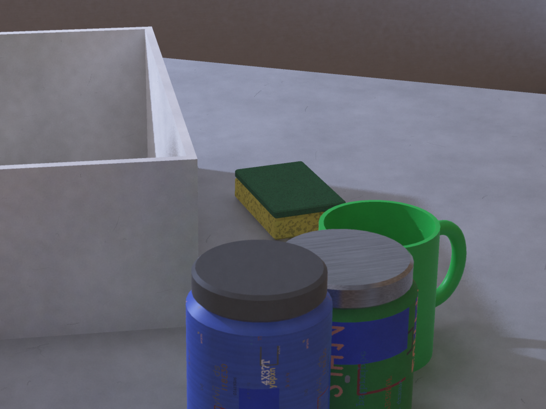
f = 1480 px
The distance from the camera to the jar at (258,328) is 72.5 centimeters.
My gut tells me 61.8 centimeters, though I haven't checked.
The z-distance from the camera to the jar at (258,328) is 72.5 centimeters.
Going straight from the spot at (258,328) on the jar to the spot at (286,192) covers 42 centimeters.
